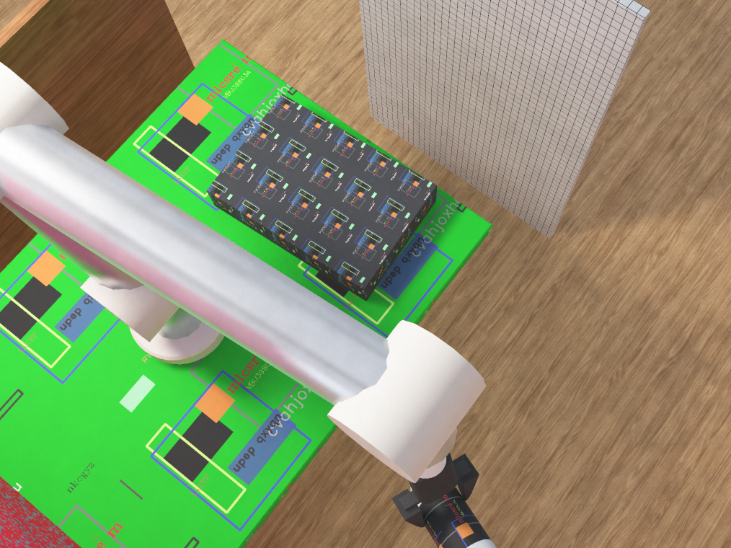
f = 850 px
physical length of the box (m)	0.291
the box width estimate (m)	0.201
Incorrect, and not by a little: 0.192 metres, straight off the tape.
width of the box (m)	0.192
